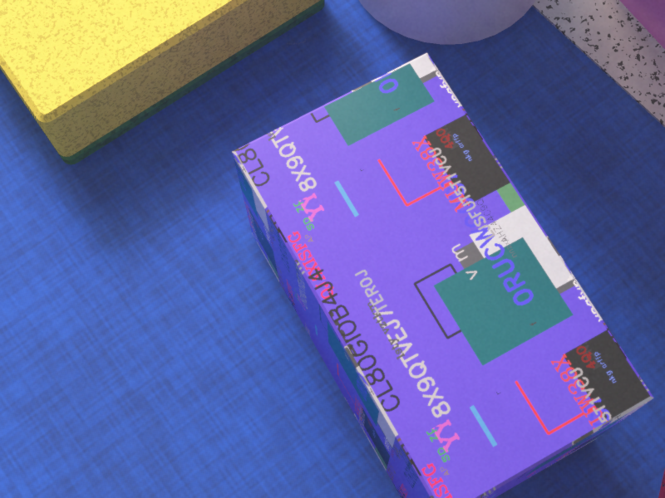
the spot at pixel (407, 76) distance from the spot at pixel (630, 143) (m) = 0.11
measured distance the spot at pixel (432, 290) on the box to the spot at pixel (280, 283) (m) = 0.086
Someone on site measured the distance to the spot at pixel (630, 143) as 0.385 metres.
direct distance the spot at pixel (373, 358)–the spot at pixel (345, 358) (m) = 0.015
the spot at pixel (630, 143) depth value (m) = 0.385
